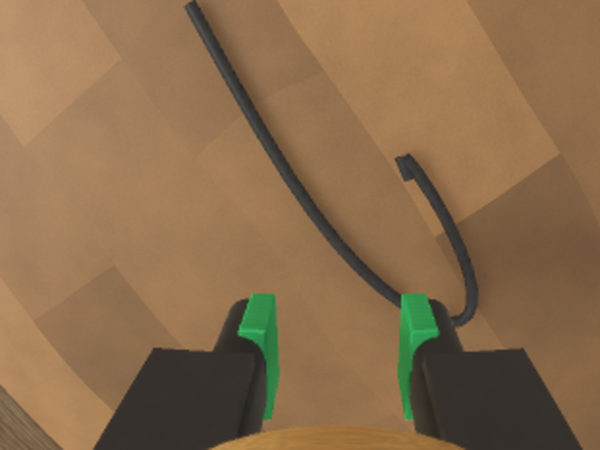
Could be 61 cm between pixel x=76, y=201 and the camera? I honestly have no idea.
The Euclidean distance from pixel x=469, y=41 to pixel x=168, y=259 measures 14 cm.
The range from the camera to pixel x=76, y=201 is 21 cm.
